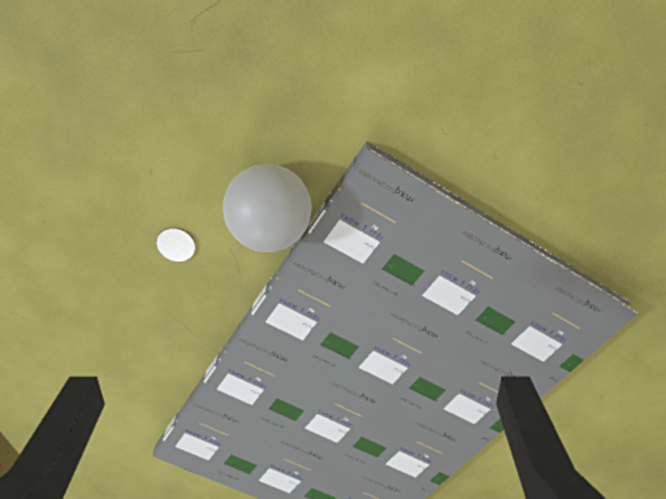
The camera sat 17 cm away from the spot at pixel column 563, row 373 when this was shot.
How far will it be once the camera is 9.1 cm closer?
7.9 cm

